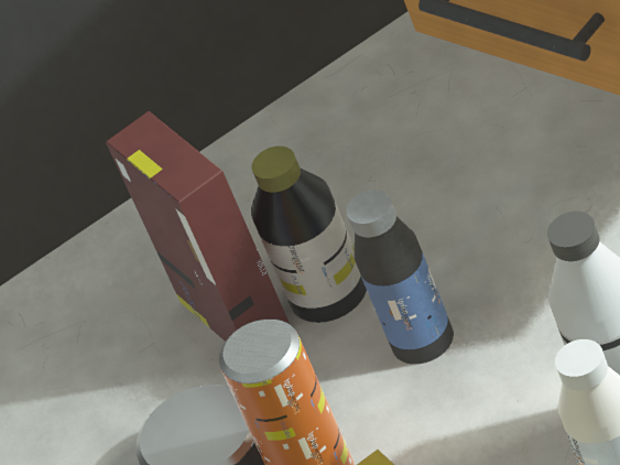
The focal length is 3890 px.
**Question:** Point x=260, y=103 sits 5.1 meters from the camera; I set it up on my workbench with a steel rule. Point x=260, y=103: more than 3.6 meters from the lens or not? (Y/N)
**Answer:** Y.

